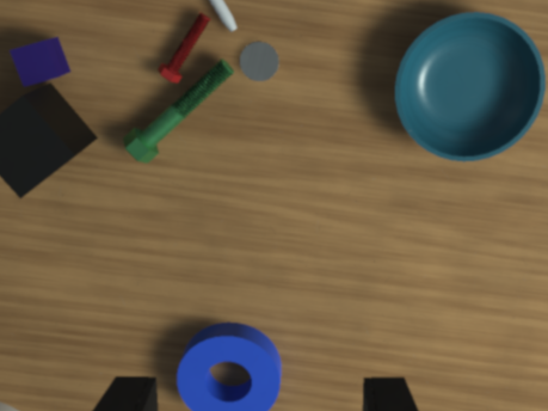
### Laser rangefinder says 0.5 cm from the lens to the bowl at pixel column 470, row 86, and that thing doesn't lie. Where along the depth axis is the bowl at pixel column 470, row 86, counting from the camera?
It looks closer to 41.7 cm, so I'd double-check that 0.5 cm.

